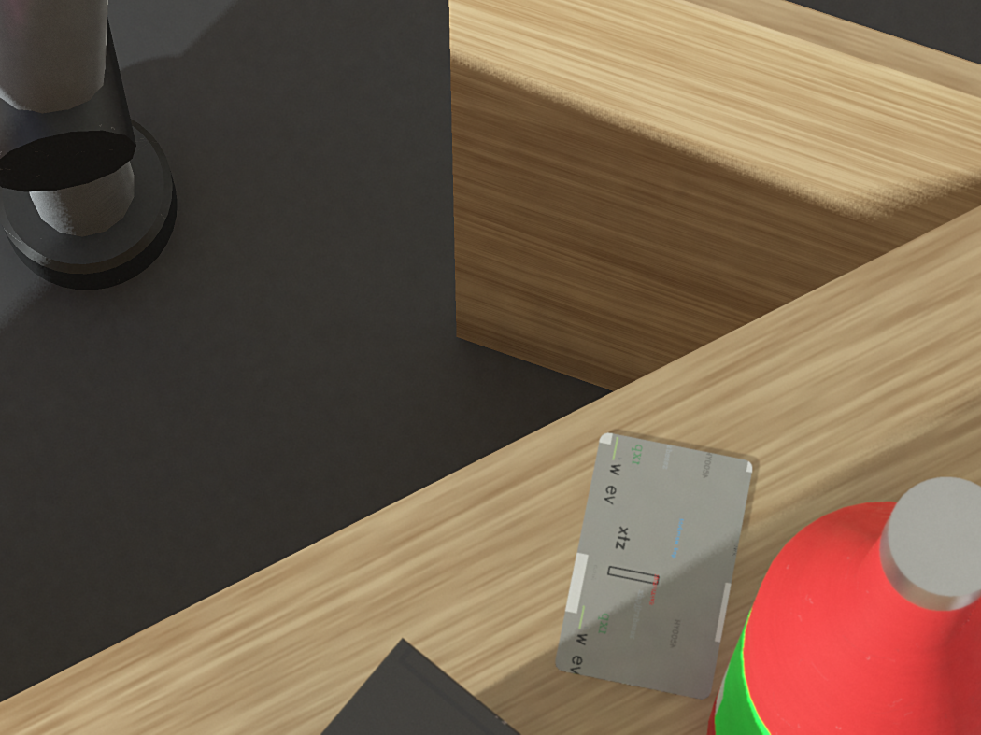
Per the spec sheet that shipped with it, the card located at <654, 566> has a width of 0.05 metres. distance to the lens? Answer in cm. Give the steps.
Physical span ≈ 5.0 cm, as given
Edge pixels: (578, 550), (731, 581)
Span in the image = √((731 - 578)² + (581 - 550)²) = 156 px
Focal length ≈ 3060 px
Distance = focal length × physical span / span in the image = 3060 × 5.0 / 156 = 98.1 cm
